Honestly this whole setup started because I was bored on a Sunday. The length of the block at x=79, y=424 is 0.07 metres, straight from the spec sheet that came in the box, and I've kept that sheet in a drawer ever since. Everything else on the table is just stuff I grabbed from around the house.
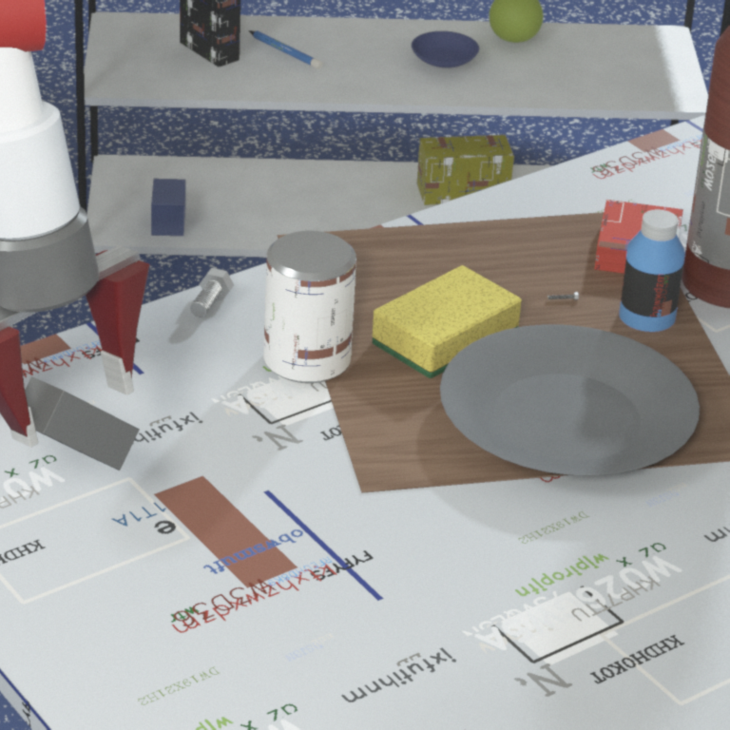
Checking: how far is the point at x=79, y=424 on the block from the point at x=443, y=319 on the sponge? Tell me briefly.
Straight line: 0.55 metres.
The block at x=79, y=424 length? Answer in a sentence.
That's given as 0.07 metres.
